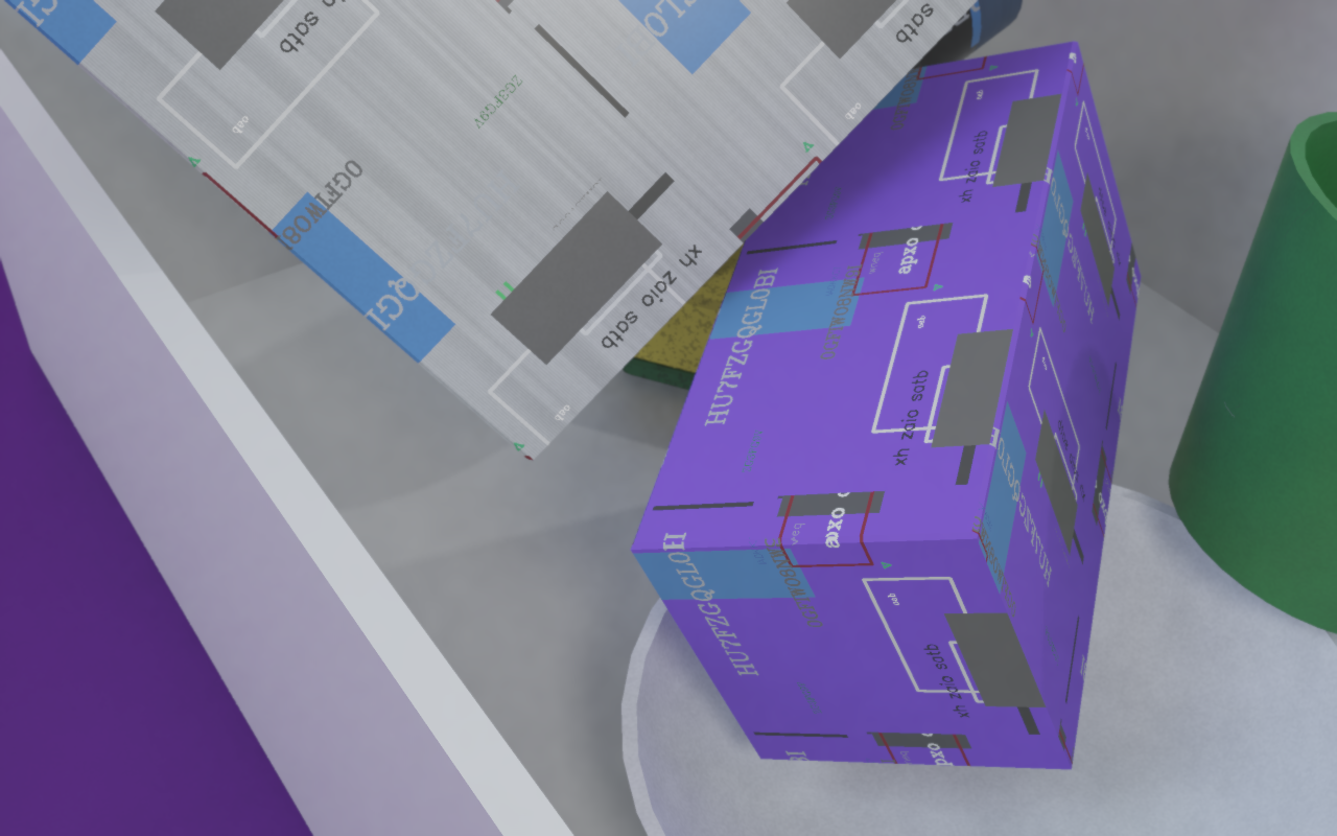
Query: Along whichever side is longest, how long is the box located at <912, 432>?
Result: close to 0.15 m
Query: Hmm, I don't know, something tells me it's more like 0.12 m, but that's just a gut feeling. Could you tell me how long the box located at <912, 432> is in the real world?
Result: Somewhere around 0.15 m.
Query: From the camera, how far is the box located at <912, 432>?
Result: 0.283 m.
